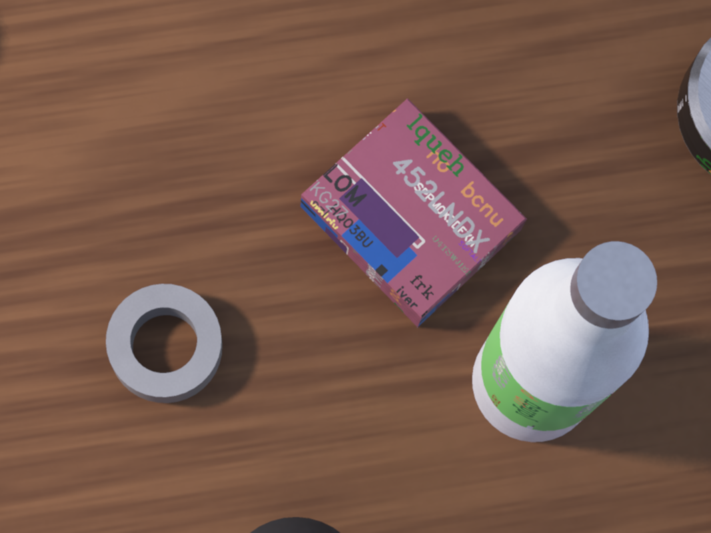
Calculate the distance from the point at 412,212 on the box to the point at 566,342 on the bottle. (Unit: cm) About 18.2 centimeters.
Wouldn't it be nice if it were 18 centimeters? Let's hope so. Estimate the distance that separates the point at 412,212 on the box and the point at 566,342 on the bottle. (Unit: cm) About 18.2 centimeters.
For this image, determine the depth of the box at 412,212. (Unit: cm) About 92.8 centimeters.
